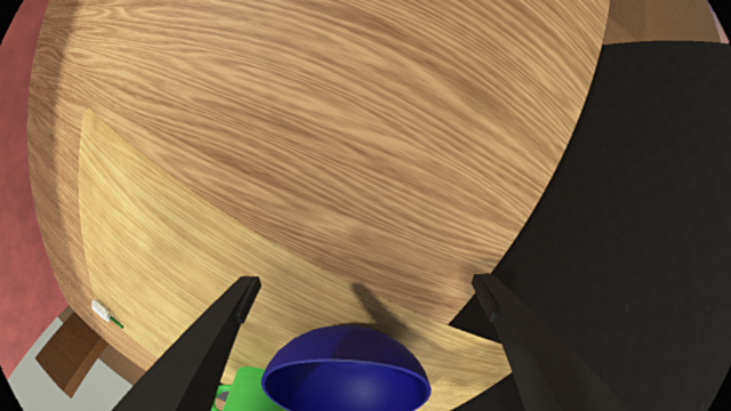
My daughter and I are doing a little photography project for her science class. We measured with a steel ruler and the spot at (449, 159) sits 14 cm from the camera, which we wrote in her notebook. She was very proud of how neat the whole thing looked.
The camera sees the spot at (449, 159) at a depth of 14 cm.
